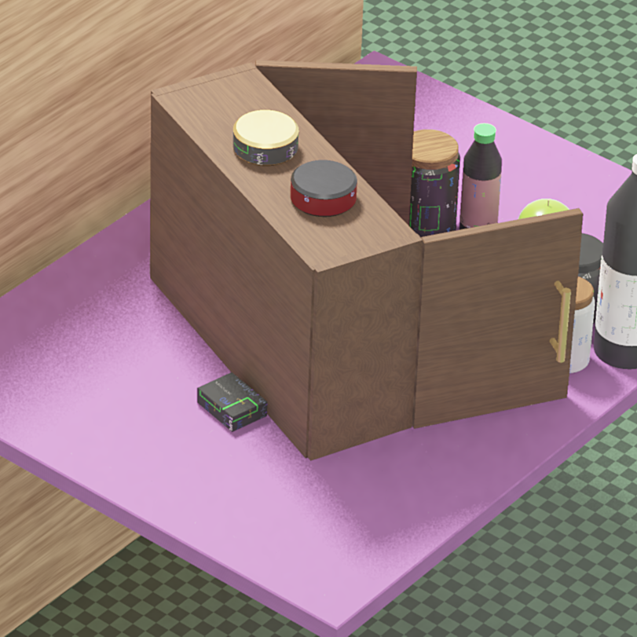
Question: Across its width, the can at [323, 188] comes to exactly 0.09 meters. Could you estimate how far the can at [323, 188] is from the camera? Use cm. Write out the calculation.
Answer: True span = 9.0 cm, as given
Opposite edges: (291, 188), (356, 188)
Apparent span = 356 - 291 = 65 px
Focal length ≈ 3920 px
Depth = focal length * true span / apparent span = 3920 * 9.0 / 65 = 542.8 cm
